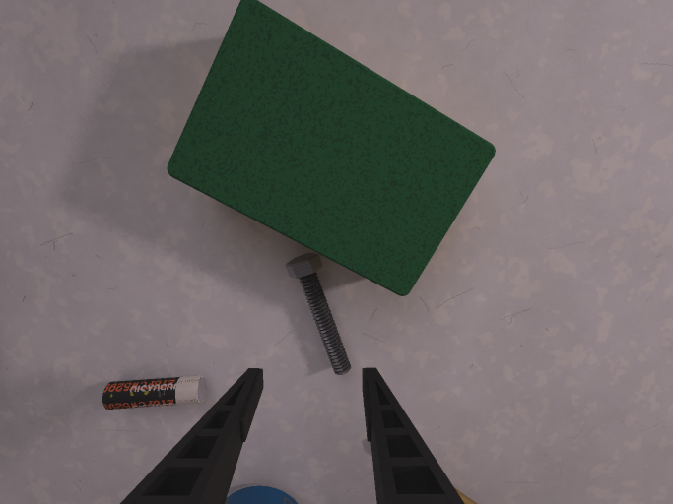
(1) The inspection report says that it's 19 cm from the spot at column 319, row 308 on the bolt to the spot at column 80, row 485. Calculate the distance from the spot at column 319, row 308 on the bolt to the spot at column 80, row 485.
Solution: 19 cm
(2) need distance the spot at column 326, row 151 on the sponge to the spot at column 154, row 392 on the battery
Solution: 15.9 cm
